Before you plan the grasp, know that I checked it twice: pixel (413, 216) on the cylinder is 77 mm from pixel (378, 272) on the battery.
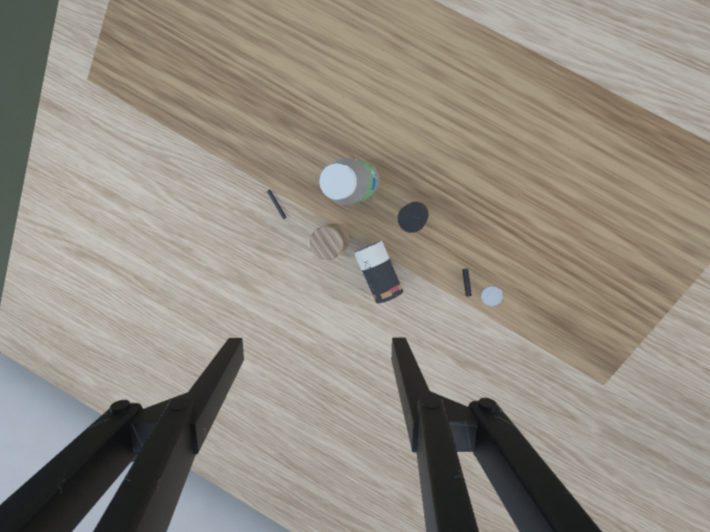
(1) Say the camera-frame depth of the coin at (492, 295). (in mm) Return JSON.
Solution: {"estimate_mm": 464}
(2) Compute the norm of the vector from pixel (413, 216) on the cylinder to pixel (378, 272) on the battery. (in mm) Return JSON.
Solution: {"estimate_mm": 77}
